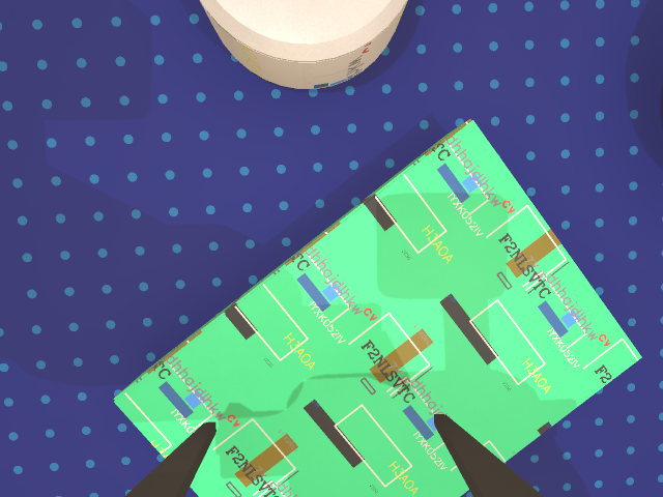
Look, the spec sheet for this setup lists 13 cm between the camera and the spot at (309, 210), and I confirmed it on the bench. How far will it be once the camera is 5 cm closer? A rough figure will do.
8 cm
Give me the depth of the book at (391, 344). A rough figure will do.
Approximately 11 cm
